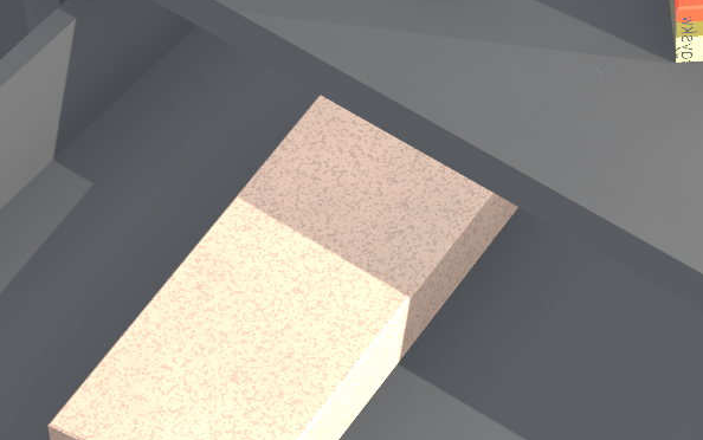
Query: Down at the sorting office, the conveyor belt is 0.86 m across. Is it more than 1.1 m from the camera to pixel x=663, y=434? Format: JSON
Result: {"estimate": true}
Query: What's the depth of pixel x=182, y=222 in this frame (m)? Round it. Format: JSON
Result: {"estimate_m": 1.5}
